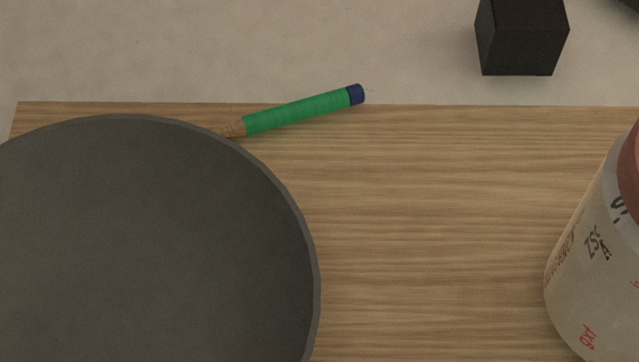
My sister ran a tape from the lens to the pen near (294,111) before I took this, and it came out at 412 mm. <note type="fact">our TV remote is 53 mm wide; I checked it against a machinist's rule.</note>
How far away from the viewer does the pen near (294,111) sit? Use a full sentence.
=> The pen near (294,111) has a depth from the camera of 412 mm.
